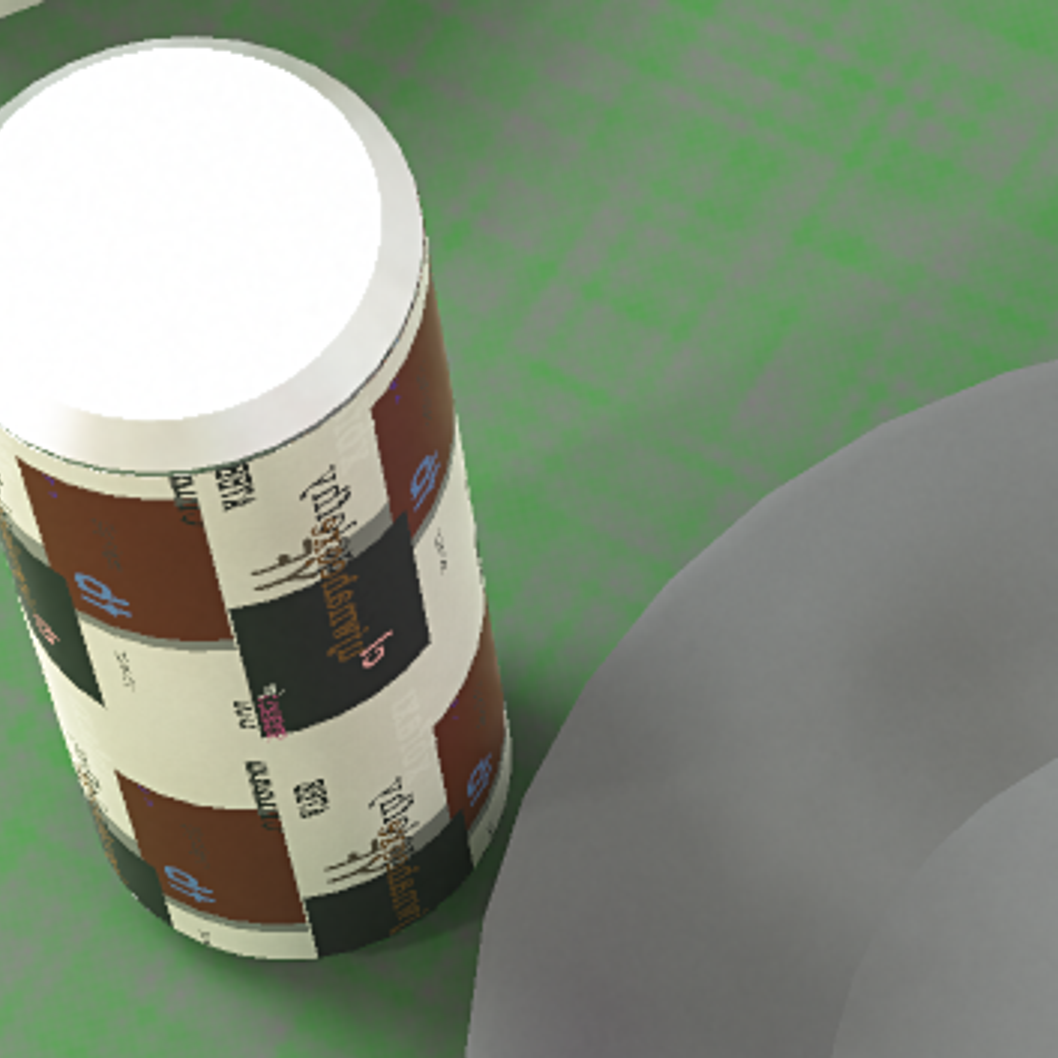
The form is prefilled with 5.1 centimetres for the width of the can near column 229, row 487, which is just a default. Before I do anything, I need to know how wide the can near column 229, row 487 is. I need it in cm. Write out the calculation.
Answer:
Distance ≈ 61.7 cm
Edges: (1, 538), (462, 462)
Span in pixels = √((462 − 1)² + (538 − 462)²) = 467 px
Focal length ≈ 5620 px
Physical span = distance × span in pixels ÷ focal length = 61.7 × 467 ÷ 5620 = 5.1 cm
